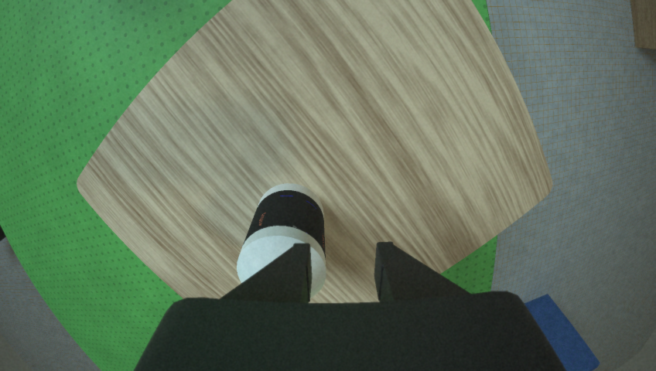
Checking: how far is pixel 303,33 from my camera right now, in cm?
Depth: 21.6 cm.
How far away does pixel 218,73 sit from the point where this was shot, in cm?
It's about 22.5 cm away.
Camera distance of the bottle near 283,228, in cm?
Roughly 19.3 cm from the viewpoint.
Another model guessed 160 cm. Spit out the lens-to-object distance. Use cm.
The camera is 19.3 cm from the bottle near 283,228.
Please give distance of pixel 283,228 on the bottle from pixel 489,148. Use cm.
Roughly 19.9 cm in a straight line.
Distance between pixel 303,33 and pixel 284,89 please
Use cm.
They're about 4.7 cm apart.
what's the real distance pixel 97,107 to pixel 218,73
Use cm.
~13.3 cm
